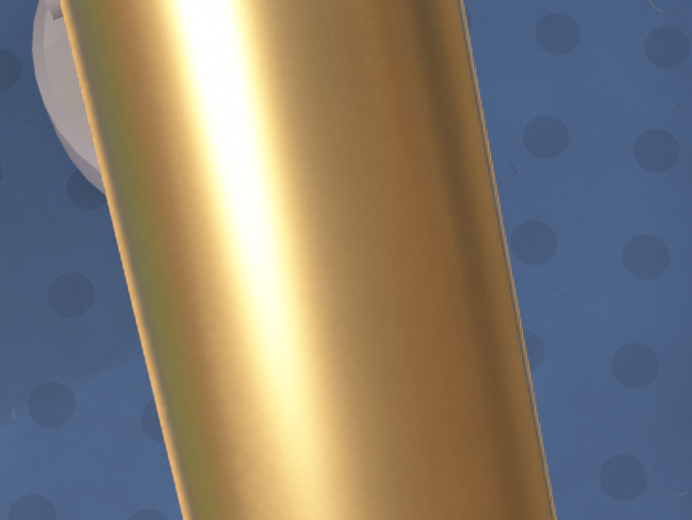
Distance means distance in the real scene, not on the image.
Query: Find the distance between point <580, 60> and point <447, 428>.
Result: 385 mm
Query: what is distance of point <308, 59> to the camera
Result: 328 mm
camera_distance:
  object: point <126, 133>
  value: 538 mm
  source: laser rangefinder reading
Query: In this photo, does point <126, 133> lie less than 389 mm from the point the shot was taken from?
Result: nope
